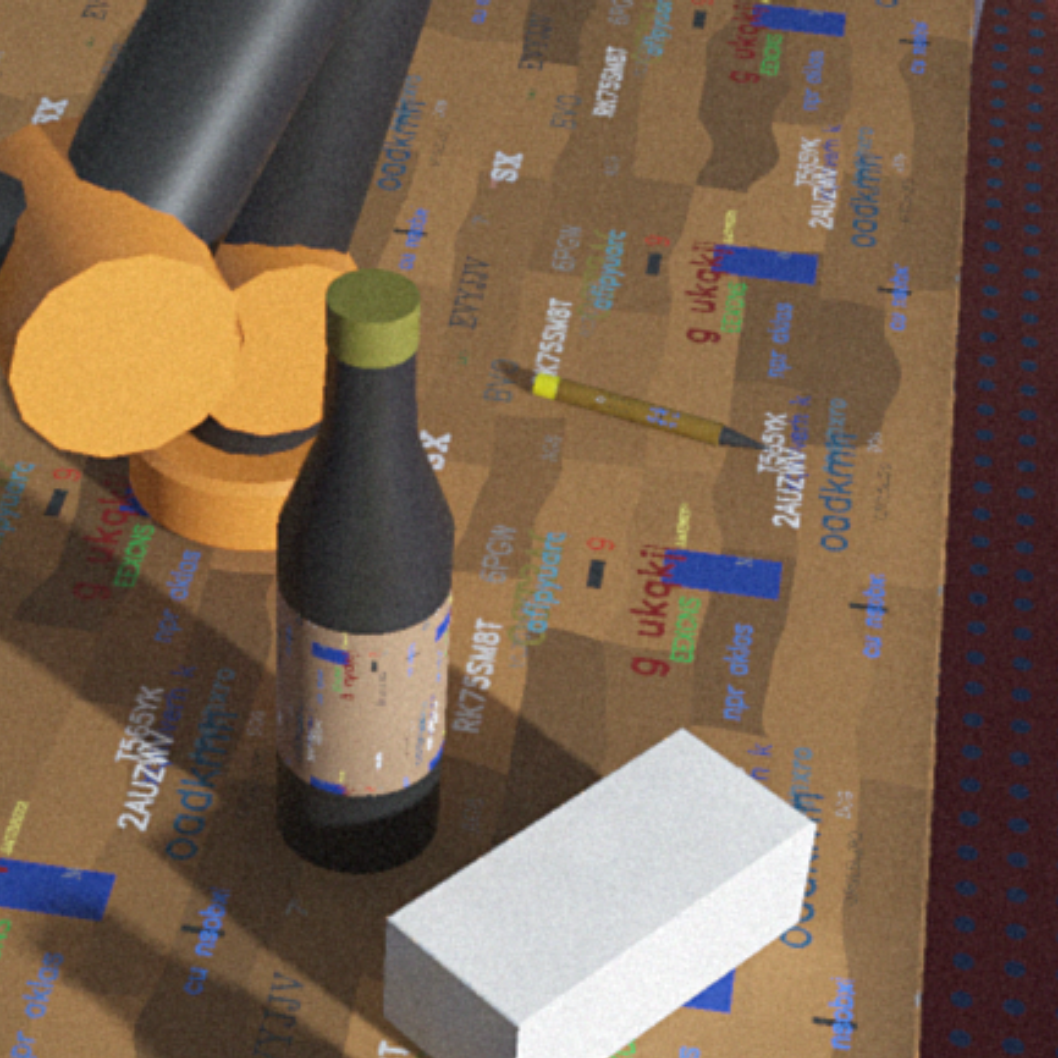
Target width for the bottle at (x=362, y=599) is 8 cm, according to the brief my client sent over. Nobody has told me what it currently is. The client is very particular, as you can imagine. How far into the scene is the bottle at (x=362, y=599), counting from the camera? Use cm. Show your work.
True span: about 5.8 cm
Opposite edges: (277, 571), (450, 571)
Span in the image = 450 - 277 = 173 px
Focal length: about 2970 px
Distance = focal length * true span / span in the image = 2970 * 5.8 / 173 = 99.6 cm
